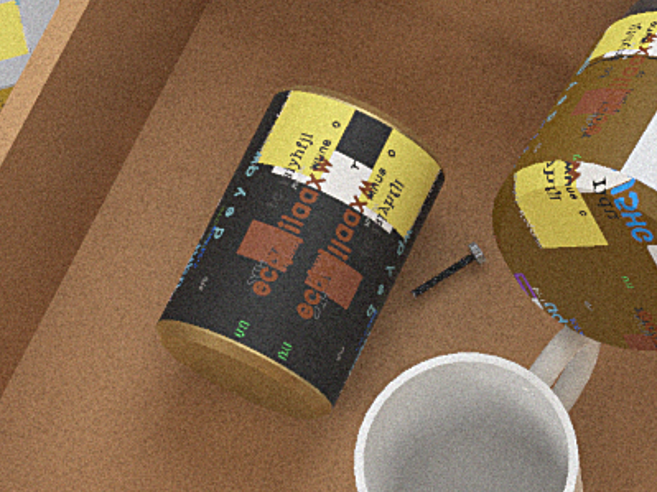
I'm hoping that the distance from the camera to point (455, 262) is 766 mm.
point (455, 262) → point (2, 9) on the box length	214 mm
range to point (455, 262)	1067 mm
